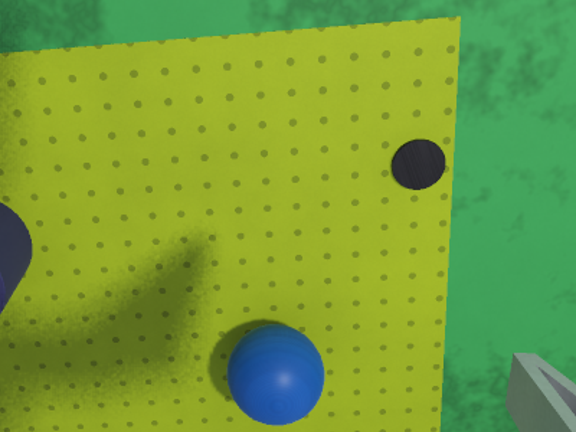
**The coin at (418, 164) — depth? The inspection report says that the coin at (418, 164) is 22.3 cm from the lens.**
22.3 cm

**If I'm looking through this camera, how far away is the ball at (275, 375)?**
21.9 cm

